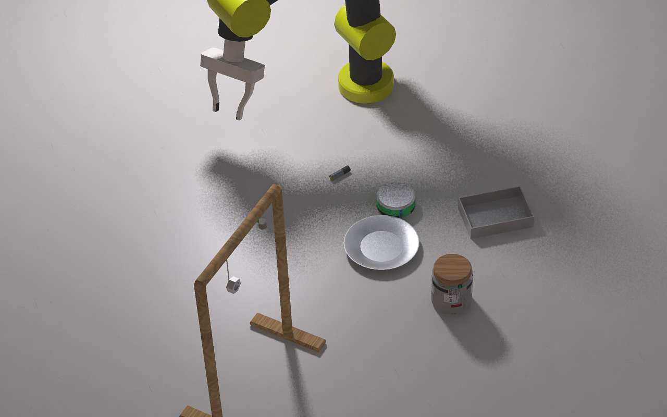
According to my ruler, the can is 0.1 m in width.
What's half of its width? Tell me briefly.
That would be 0.05 m.

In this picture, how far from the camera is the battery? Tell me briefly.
4.22 m from the camera.

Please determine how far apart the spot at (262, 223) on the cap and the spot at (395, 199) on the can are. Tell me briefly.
Straight line: 0.72 m.

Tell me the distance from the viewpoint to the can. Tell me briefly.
Depth: 4.1 m.

